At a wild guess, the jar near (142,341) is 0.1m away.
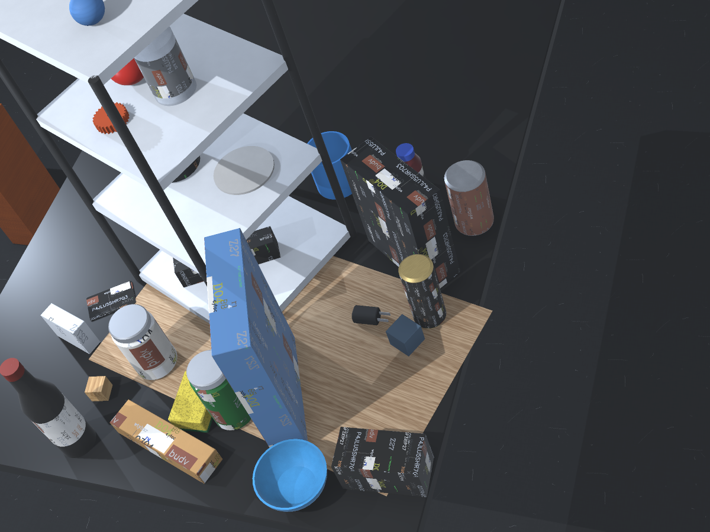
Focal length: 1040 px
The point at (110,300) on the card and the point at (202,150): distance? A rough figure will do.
Approx. 0.5m.
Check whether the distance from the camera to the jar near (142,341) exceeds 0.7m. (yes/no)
Yes.
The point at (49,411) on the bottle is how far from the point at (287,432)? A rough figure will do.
Approx. 0.4m.
